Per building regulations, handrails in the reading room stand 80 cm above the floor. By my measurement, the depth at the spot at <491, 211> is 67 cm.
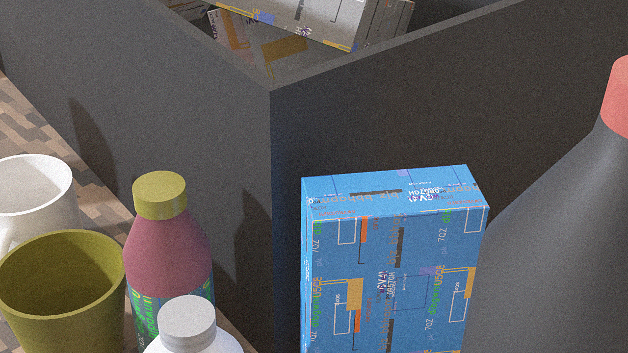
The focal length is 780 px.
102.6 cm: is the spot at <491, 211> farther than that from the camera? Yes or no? No
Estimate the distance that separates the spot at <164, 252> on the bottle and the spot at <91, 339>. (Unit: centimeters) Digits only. 9.5
